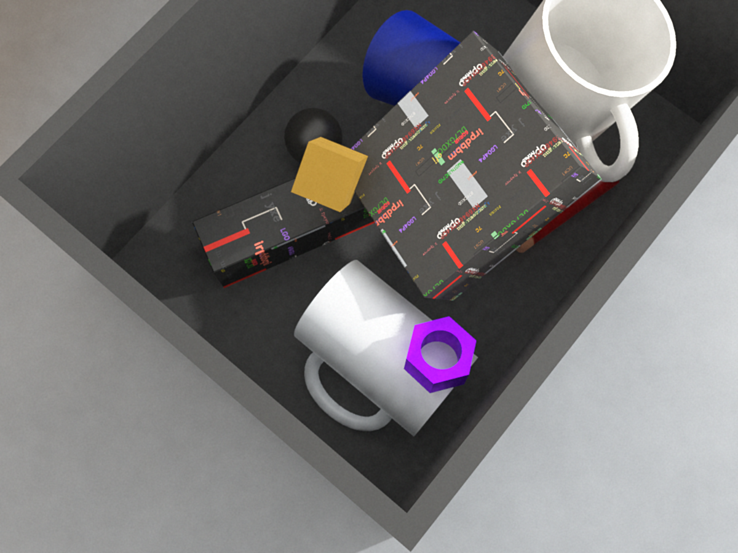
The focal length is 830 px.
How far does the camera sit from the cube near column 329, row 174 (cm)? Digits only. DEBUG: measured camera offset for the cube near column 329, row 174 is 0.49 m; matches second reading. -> 49
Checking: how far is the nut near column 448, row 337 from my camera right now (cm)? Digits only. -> 50
